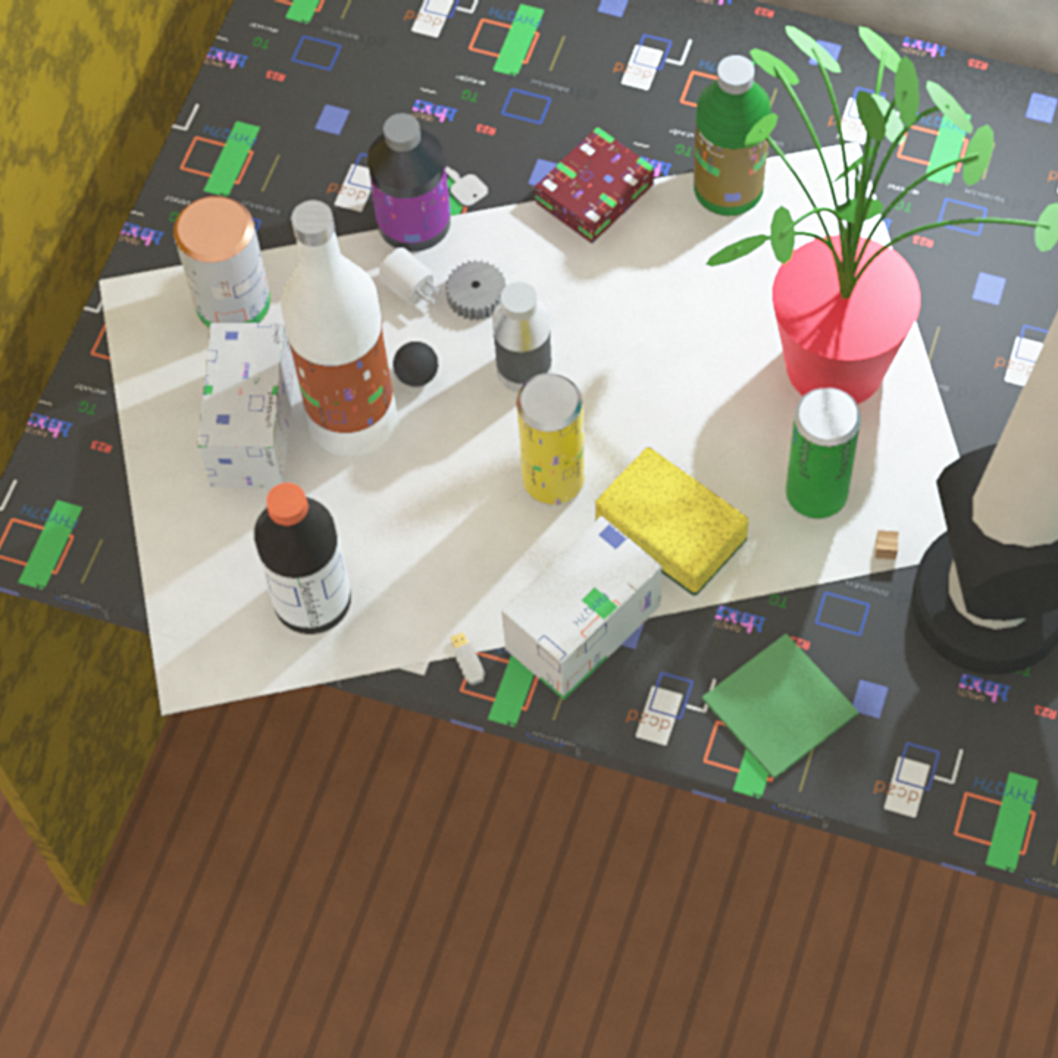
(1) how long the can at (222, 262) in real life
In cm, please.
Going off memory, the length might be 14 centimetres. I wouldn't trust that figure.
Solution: approximately 11 centimetres
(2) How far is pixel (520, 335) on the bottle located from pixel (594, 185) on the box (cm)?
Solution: approximately 21 centimetres
